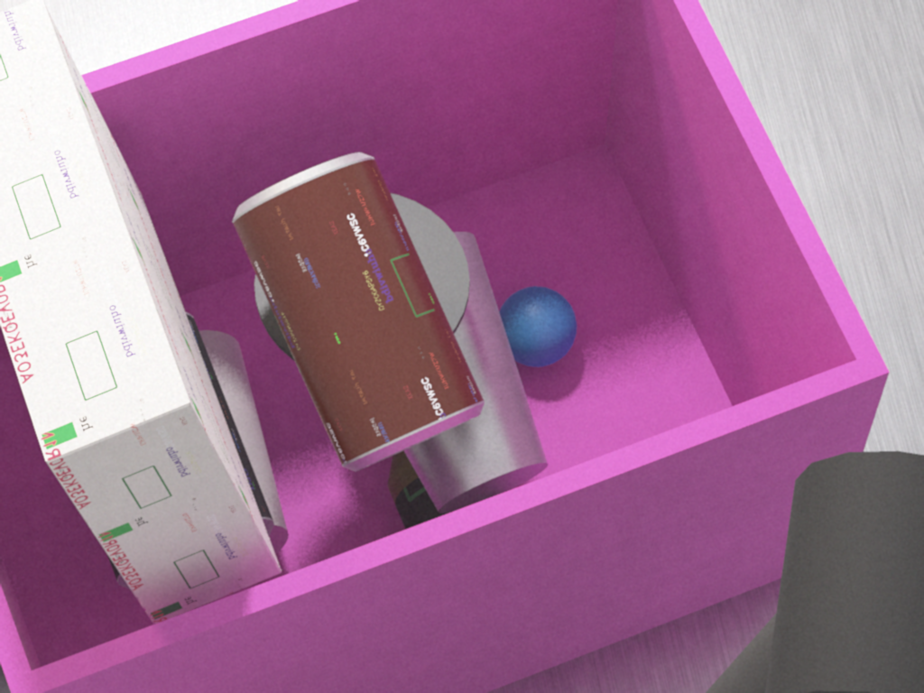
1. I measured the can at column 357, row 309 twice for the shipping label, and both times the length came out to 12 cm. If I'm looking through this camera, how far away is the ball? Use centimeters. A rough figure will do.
136 cm
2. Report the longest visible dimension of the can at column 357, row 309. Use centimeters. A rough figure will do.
12 cm
